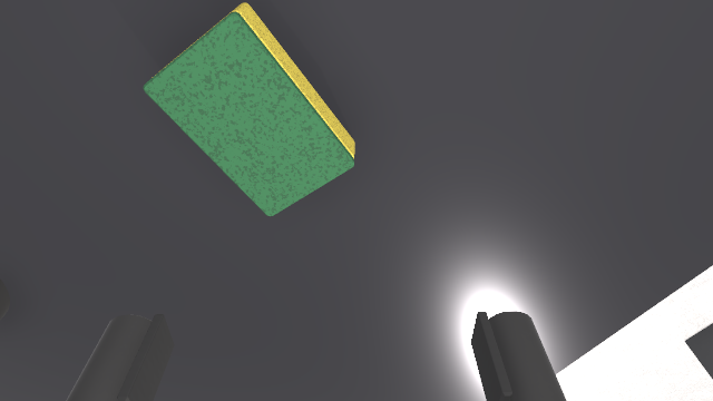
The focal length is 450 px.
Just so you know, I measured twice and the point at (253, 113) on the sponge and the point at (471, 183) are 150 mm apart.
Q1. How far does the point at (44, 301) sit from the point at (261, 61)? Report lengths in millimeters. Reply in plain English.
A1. 291 mm

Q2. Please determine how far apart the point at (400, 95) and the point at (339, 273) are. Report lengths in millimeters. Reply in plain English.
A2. Straight line: 149 mm.

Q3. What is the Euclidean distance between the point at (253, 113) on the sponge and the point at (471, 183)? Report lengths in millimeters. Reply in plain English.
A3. Using the given value, 150 mm.

